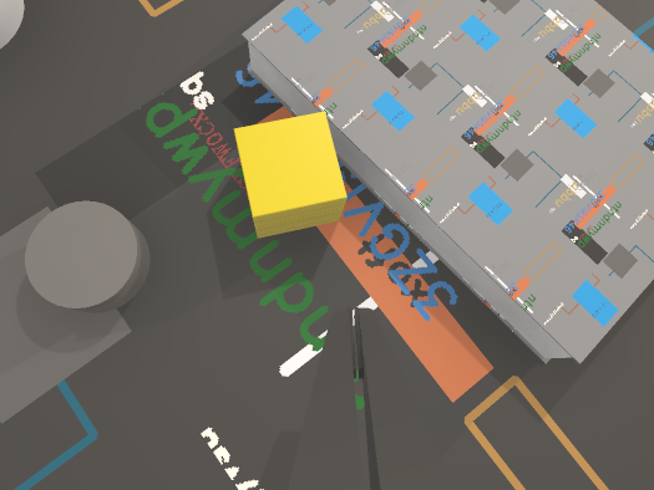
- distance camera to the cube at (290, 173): 0.23 m.
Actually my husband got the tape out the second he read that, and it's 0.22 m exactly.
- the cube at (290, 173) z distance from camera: 0.22 m.
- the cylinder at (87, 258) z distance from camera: 0.22 m.
